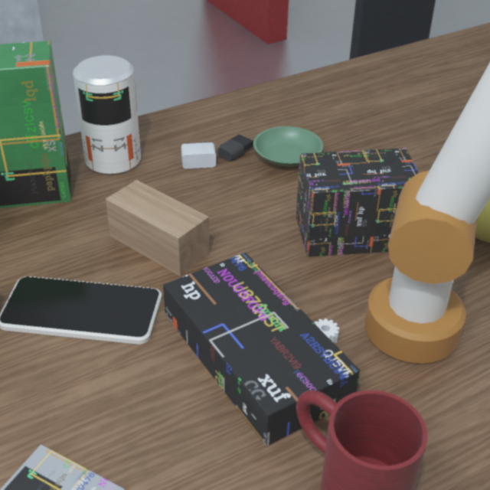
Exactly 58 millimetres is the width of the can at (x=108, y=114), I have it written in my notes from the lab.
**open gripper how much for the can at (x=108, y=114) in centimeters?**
5.8 cm

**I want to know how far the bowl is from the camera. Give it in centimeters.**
About 86.4 cm

